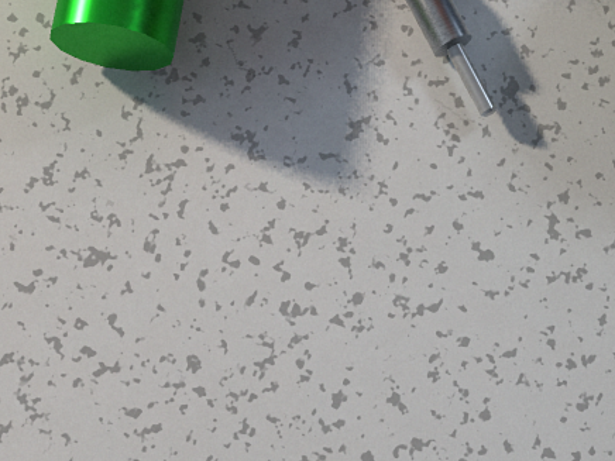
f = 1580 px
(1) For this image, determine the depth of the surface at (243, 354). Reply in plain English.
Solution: I'd say 34.1 cm.
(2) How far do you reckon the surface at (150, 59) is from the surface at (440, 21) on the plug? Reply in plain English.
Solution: Straight line: 6.5 cm.
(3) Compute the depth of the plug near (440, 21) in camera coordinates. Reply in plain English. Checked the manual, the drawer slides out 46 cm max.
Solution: I'd say 35.1 cm.
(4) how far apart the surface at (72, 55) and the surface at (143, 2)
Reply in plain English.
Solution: They're about 2.7 cm apart.
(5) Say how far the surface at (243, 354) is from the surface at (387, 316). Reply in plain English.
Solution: 3.2 cm or so.
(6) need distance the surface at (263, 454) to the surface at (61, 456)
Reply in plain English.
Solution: Estimated: 4.2 cm.
